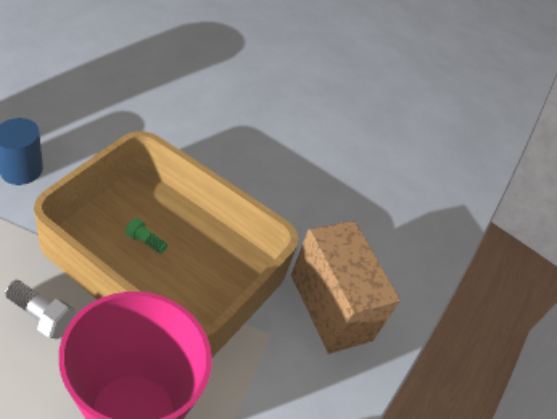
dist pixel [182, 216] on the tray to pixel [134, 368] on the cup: 15 centimeters.
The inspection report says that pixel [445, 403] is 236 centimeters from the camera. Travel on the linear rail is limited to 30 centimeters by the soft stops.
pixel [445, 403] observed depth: 236 centimeters.
